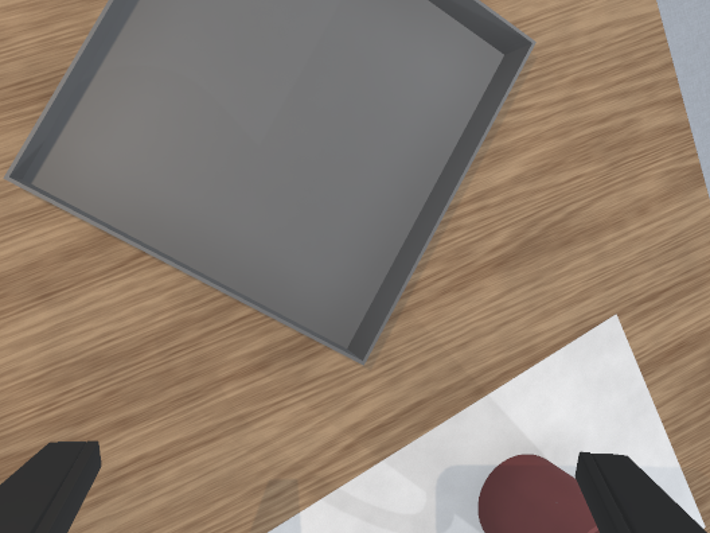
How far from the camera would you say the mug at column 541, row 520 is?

17.1 inches or so.

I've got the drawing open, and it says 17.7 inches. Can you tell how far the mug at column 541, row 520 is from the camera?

The stated value is 17.7 inches.

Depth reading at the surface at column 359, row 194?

The depth is 18.5 inches.

